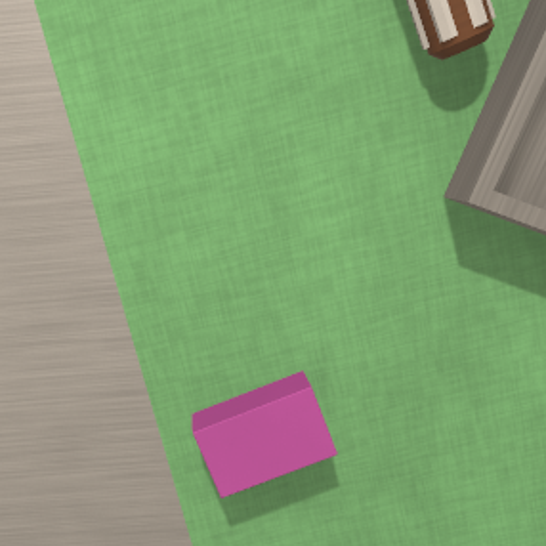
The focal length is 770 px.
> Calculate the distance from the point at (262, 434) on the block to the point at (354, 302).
Approximately 5.5 cm
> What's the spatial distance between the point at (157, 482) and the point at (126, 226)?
Approximately 9.3 cm
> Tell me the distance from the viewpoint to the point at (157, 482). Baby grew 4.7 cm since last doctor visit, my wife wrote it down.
Approximately 27.4 cm
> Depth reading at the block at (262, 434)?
Approximately 25.5 cm
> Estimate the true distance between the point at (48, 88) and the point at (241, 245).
Approximately 8 cm
